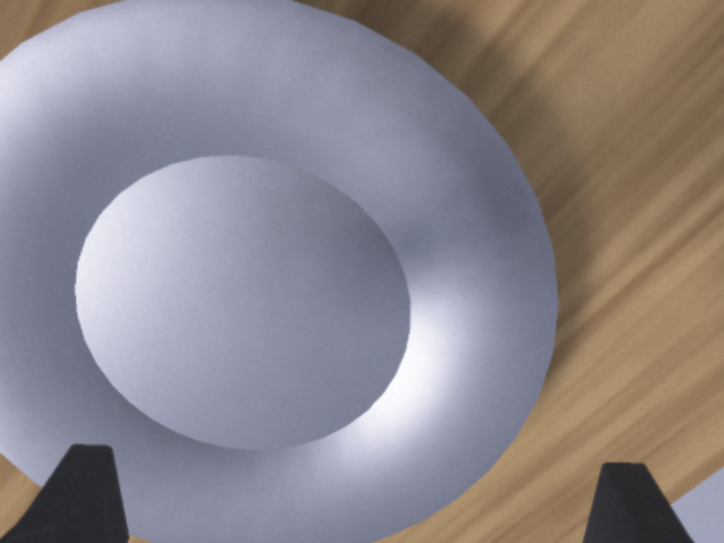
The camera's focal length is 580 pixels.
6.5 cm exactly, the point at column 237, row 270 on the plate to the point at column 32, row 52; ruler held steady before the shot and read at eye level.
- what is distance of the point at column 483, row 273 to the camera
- That's 14.1 cm.
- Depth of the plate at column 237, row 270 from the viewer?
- That's 14.8 cm.
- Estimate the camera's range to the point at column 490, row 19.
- The depth is 12.7 cm.
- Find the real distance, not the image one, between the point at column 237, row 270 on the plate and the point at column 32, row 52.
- It comes to 6.5 cm.
